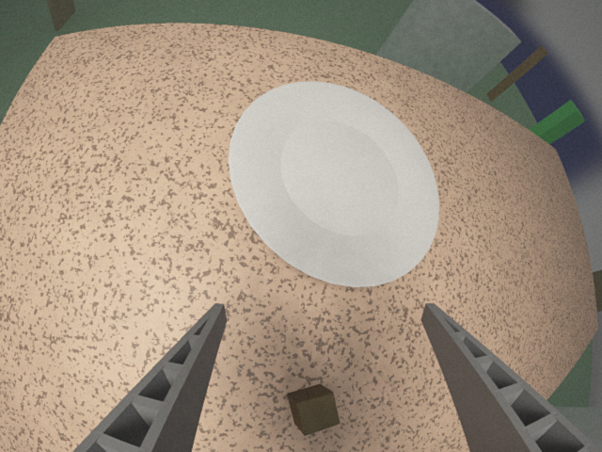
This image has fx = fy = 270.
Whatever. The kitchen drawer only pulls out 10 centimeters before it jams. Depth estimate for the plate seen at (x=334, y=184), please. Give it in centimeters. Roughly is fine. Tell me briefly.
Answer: The depth is 28 centimeters.
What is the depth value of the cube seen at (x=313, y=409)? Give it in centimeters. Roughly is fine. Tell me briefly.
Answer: 17 centimeters, roughly.
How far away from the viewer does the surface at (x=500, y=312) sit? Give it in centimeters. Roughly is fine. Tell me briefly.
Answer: It's roughly 31 centimeters from the lens.
